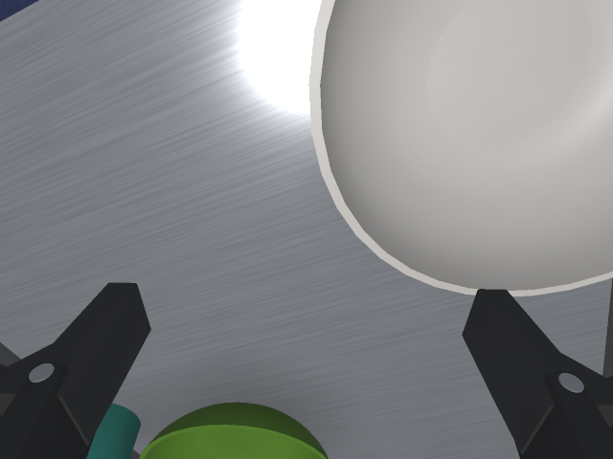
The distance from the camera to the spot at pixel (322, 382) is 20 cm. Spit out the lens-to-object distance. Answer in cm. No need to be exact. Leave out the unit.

20

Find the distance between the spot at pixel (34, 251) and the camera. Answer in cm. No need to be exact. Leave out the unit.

15

